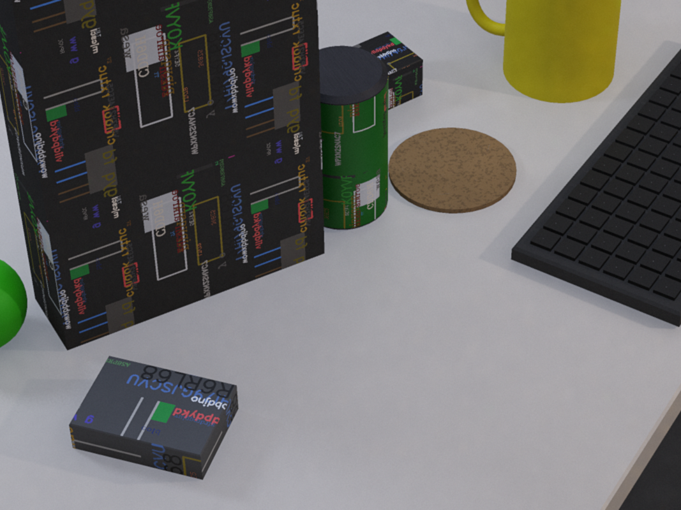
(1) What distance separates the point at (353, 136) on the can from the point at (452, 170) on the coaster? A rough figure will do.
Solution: 5 inches
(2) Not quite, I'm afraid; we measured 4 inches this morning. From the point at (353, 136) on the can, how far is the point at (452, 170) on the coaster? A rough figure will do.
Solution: 4 inches
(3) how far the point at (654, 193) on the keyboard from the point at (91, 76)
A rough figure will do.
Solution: 14 inches
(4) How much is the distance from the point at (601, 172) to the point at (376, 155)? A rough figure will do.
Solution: 5 inches
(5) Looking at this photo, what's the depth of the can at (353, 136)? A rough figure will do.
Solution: 41 inches
